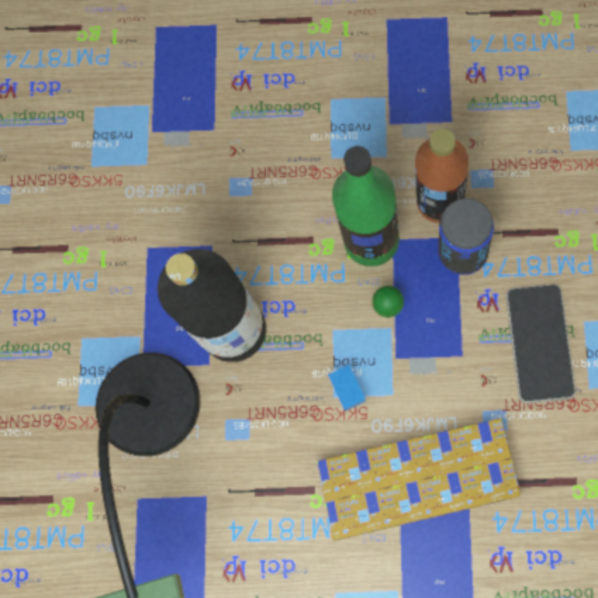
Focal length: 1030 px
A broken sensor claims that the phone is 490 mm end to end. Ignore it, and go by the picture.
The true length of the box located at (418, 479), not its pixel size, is 239 mm.
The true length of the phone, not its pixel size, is 152 mm.
